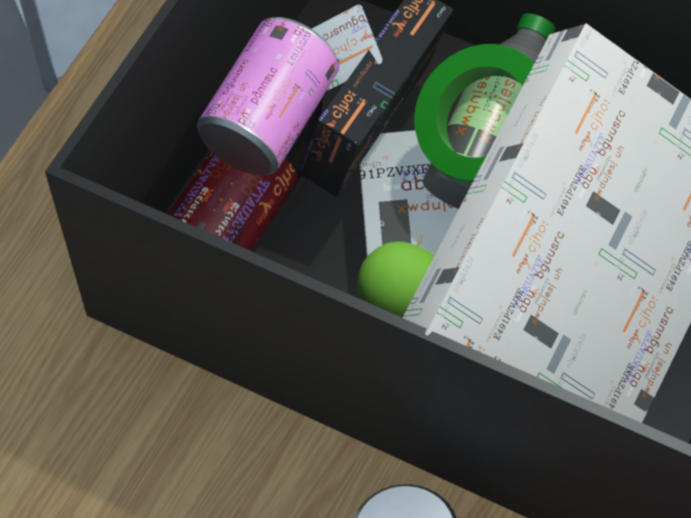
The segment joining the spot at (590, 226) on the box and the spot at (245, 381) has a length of 0.34 meters.
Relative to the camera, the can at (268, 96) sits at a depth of 2.09 meters.
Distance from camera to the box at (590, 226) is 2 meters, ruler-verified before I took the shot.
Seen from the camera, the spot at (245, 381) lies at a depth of 2.16 meters.
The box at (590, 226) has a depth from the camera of 2 meters.
